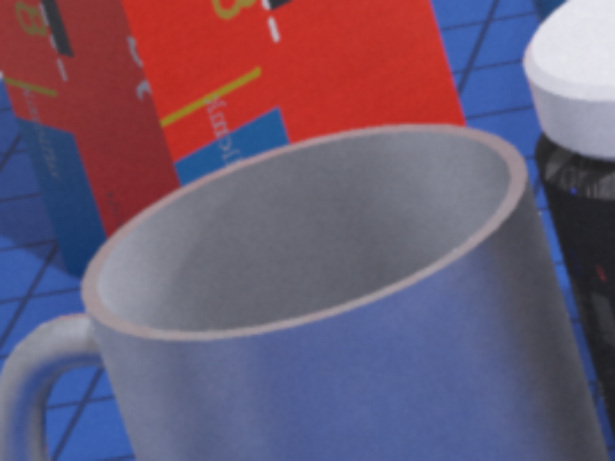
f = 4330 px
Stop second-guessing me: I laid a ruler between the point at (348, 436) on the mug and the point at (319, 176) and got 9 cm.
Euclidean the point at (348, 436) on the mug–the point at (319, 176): 9 cm
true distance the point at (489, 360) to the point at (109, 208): 34 cm
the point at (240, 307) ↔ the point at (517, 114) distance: 32 cm
